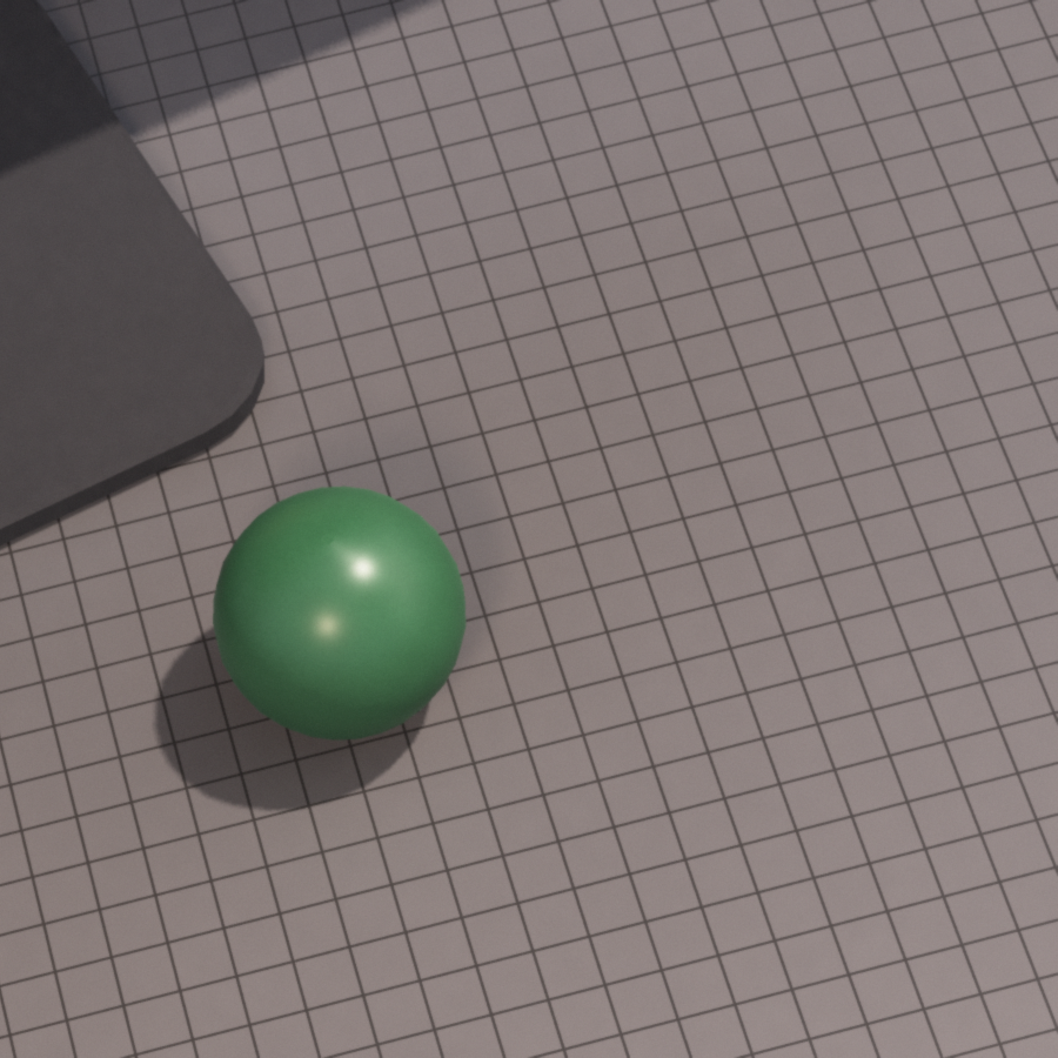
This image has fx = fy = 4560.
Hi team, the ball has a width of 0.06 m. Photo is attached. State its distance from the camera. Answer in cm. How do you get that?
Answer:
Actual size = 6.0 cm (your figure)
Edge pixels: (250, 524), (428, 701)
Apparent size = sqrt((428 - 250)^2 + (701 - 524)^2) = 251 px
Depth = focal length * actual size / apparent size = 4560 * 6.0 / 251 = 109.0 cm
